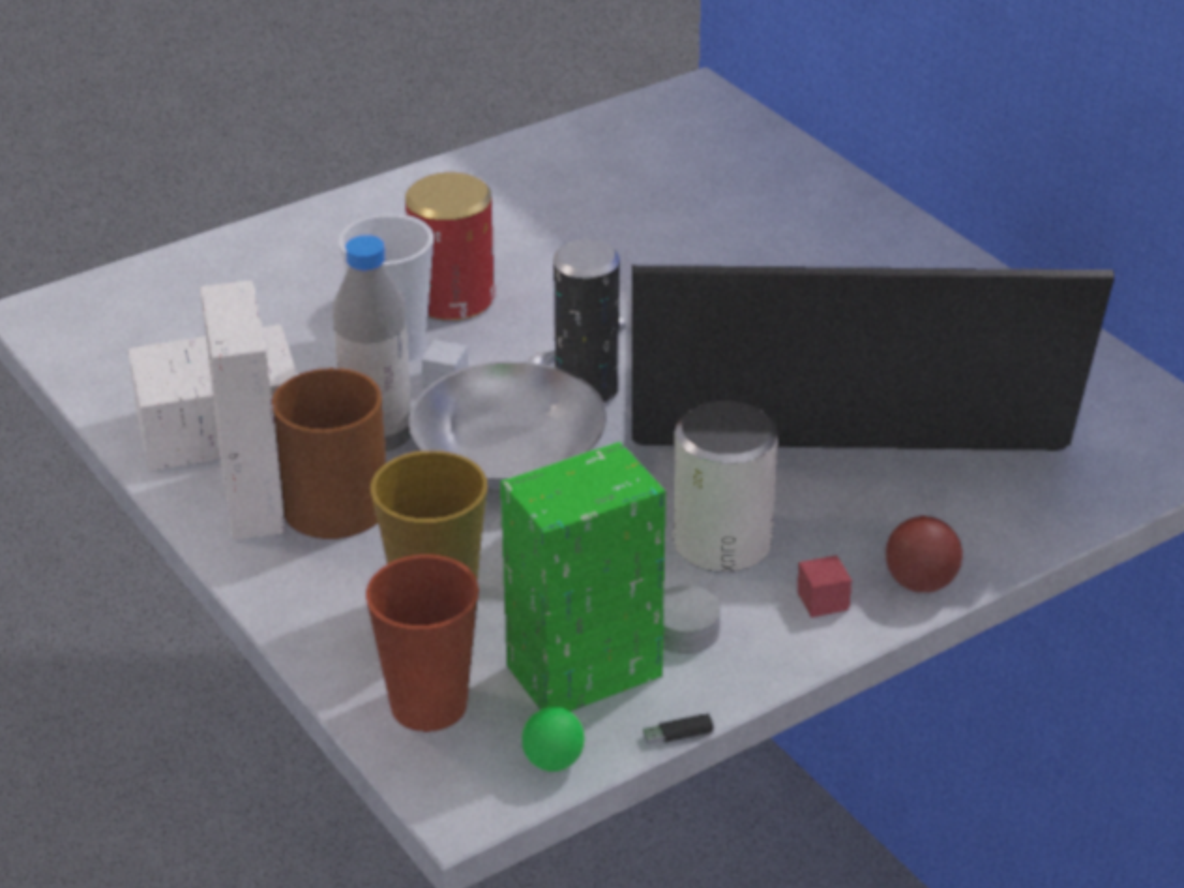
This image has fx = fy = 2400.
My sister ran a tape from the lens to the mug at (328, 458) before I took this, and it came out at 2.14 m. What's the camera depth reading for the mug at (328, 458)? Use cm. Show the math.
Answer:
Depth ≈ 214.0 cm, as given
No estimate is needed, so the answer is 214.0 cm.
